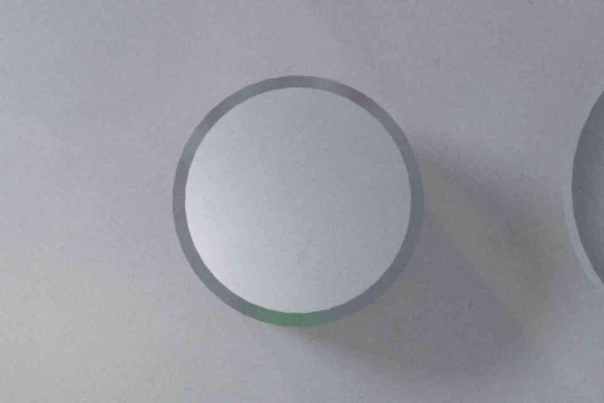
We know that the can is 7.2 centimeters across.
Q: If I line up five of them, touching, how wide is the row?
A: 36 centimeters
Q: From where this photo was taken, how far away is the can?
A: 54.4 centimeters
